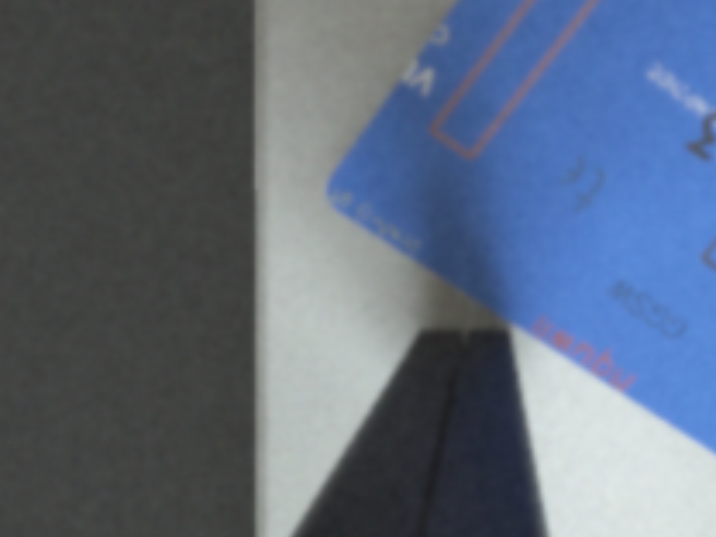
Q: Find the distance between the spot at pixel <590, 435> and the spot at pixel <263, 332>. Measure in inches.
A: about 1.8 inches
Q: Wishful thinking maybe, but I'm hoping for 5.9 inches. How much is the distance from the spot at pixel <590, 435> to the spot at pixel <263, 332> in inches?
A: about 1.8 inches
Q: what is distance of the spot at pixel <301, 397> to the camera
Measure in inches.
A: about 4.9 inches
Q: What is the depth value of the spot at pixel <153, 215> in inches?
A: about 34.8 inches
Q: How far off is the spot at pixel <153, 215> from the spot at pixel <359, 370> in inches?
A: about 31 inches
